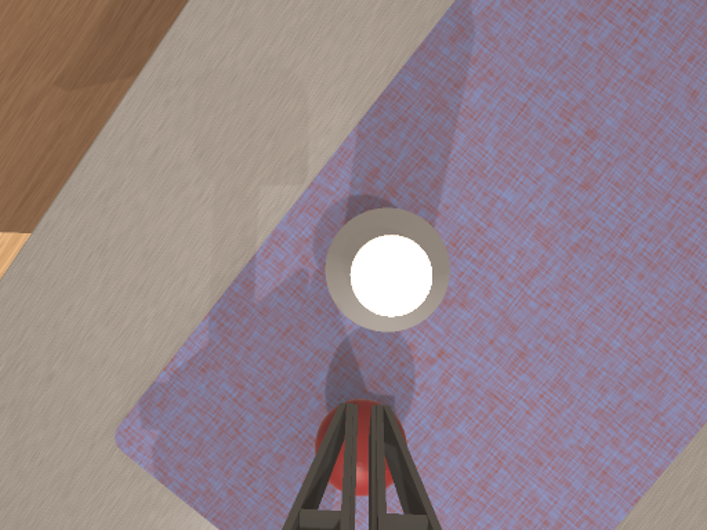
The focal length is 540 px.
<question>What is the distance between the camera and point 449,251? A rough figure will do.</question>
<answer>36cm.</answer>
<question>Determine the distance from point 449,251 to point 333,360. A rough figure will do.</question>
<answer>11cm.</answer>
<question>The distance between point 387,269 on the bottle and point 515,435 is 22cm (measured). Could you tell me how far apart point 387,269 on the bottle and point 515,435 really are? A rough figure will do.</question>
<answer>22cm.</answer>
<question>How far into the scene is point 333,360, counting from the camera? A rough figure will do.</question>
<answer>37cm.</answer>
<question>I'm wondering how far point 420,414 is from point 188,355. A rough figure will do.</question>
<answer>16cm.</answer>
